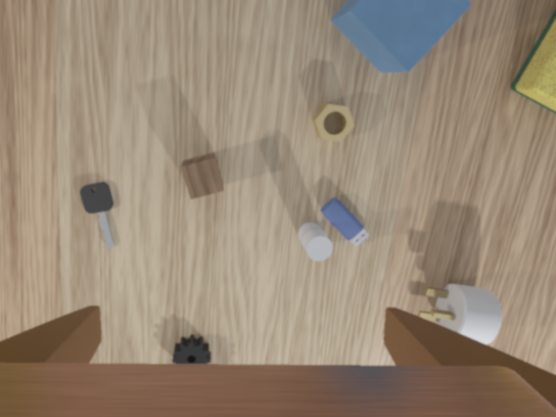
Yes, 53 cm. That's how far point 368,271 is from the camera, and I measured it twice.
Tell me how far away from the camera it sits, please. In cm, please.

53 cm.

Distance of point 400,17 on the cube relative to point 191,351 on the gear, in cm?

38 cm.

